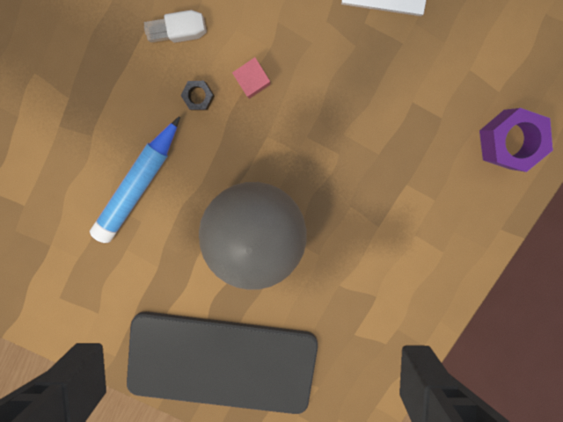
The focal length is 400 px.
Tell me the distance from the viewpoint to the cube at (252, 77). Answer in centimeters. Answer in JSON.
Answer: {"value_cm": 26.9}
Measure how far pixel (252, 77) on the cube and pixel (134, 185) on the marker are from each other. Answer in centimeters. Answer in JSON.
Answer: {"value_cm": 11.1}
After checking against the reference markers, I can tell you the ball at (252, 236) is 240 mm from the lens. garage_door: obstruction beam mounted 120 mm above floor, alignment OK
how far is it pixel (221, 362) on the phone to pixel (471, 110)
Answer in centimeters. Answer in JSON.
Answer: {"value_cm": 27.5}
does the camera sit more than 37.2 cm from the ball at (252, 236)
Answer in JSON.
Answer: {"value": false}
